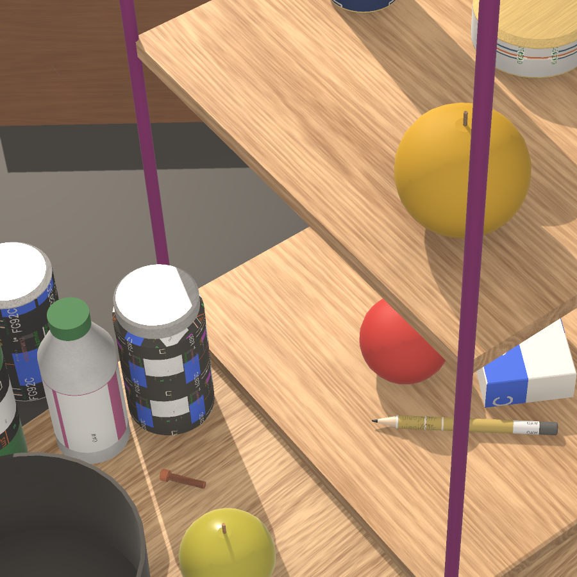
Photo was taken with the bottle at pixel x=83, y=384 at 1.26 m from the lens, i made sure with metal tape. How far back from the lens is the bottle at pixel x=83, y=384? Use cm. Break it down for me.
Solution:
Depth ≈ 126.0 cm (as stated)
So the depth is 126.0 cm.
